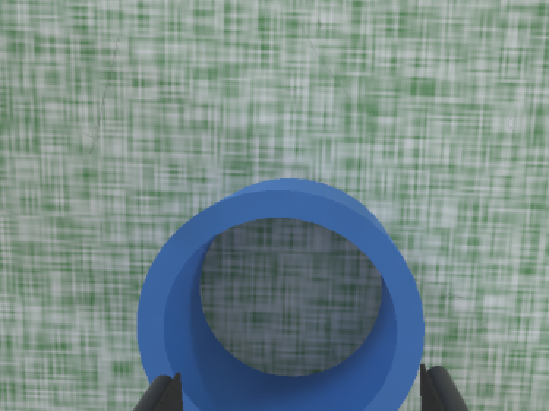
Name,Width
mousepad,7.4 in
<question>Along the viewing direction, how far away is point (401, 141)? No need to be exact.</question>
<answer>About 8 in</answer>
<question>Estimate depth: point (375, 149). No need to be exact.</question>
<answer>About 8 in</answer>
